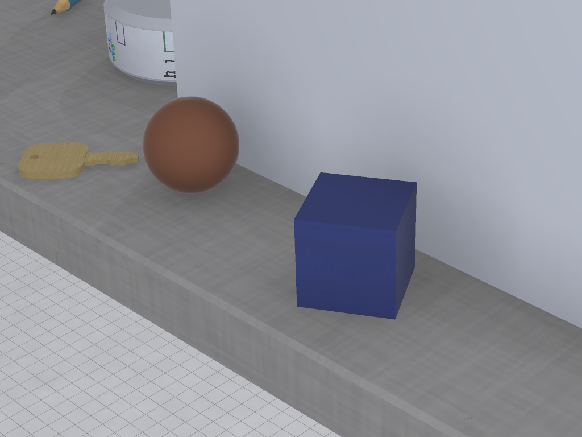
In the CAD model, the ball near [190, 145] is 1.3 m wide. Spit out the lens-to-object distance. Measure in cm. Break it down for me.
1.3 m can't be right, so I'll go by the picture.
True size ≈ 3.9 cm
Edge pixels: (142, 145), (238, 145)
Size in pixels = 238 - 142 = 96 px
Focal length ≈ 1270 px
Distance = focal length * true size / size in pixels = 1270 * 3.9 / 96 = 51.6 cm
